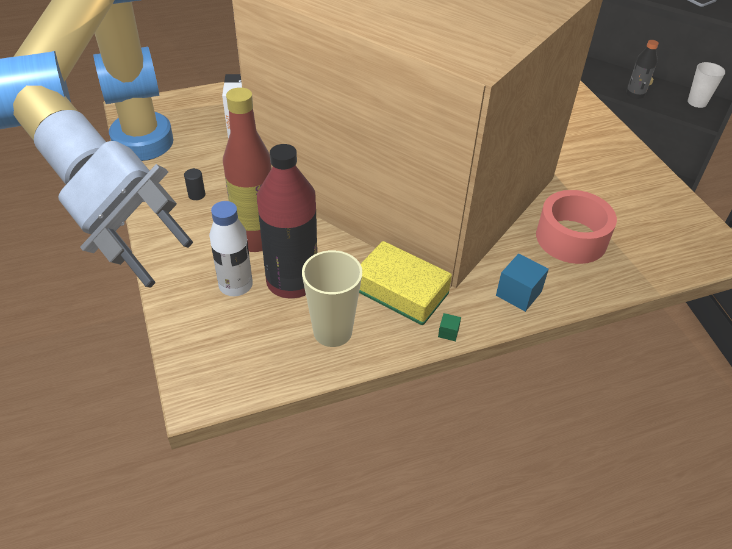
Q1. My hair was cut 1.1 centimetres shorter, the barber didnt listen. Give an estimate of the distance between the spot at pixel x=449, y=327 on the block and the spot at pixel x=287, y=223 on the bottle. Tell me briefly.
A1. Close to 23.4 centimetres.

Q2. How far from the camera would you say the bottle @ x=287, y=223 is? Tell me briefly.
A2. 83.5 centimetres.

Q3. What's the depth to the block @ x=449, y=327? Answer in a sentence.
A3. Its depth is about 87.6 centimetres.

